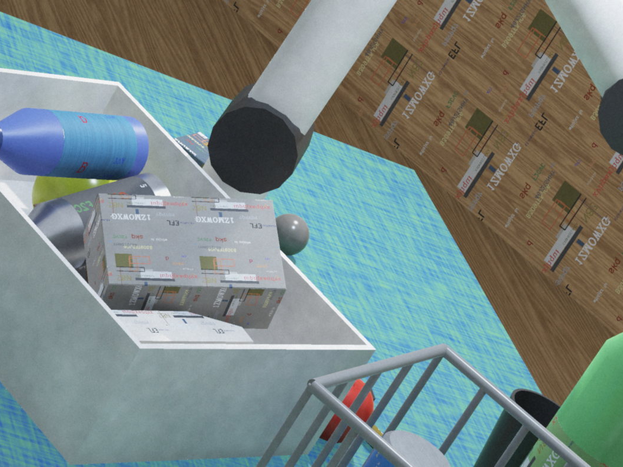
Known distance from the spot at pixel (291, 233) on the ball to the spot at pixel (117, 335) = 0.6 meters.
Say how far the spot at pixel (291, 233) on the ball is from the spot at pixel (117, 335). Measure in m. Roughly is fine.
0.6
